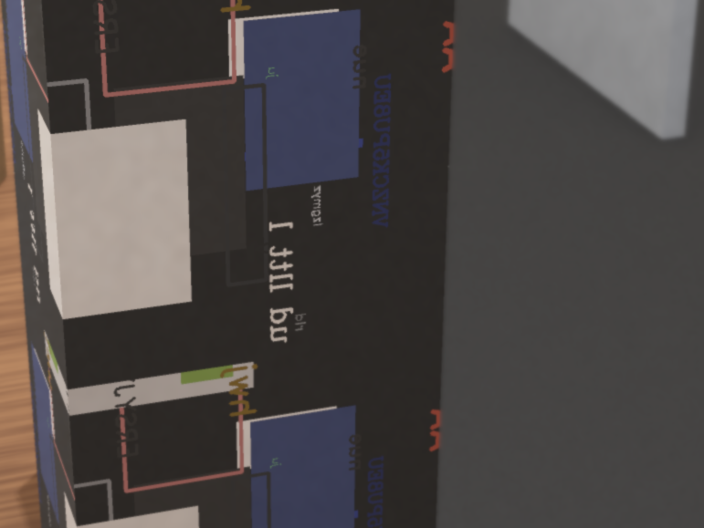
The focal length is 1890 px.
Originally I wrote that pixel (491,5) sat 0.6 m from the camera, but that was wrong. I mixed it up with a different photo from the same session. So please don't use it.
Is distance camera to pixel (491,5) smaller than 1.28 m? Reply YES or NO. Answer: NO
